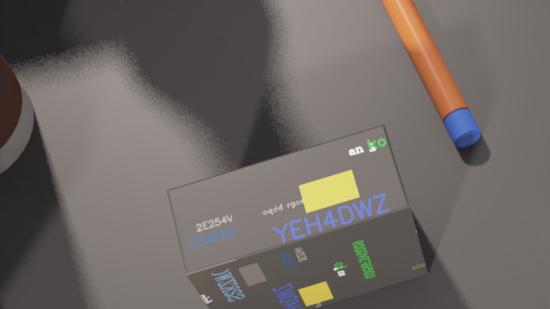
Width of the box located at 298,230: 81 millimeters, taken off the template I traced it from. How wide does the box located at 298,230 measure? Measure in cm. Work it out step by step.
True span = 8.1 cm (as stated)
Answer: 8.1 cm
